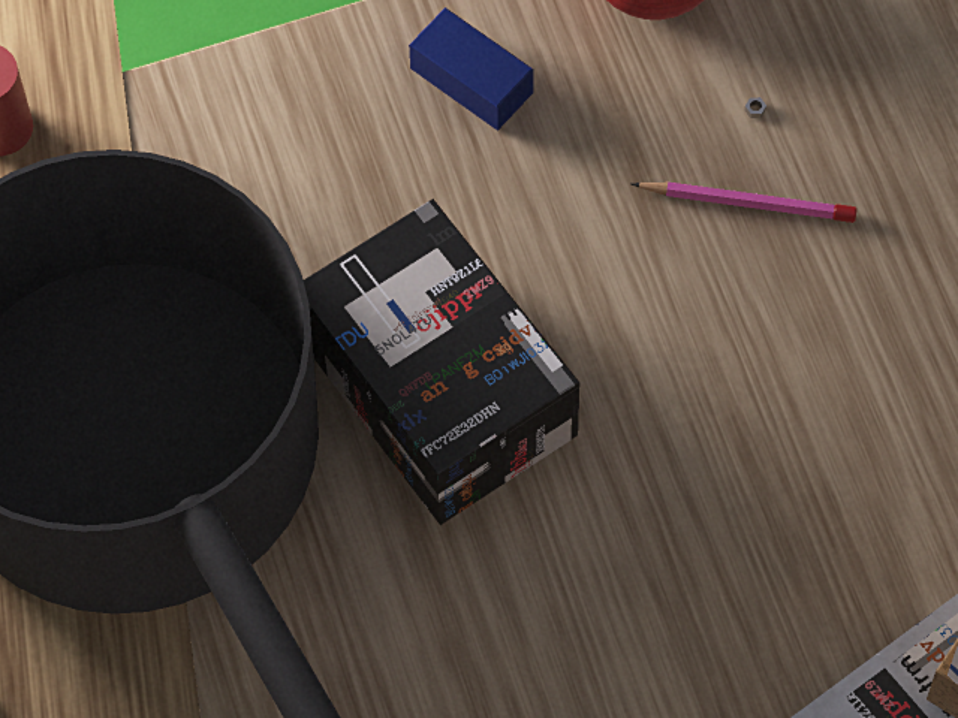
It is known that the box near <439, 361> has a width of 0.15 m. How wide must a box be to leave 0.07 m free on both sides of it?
0.29 m
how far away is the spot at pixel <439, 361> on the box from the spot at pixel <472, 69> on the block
0.21 m
